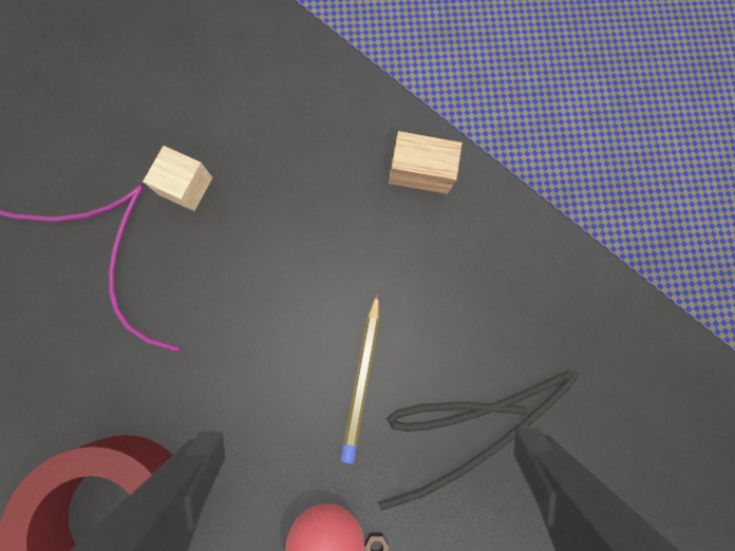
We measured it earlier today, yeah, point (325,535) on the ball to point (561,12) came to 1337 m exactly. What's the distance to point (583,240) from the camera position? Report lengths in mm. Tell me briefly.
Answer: 414 millimetres, roughly.
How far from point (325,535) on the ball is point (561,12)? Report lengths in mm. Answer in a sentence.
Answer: It looks closer to 1337 millimetres, so I'd double-check that 1337 m.
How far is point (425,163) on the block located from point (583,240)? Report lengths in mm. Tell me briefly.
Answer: Approximately 160 millimetres.
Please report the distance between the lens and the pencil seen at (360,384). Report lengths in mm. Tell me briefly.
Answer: Roughly 376 millimetres.
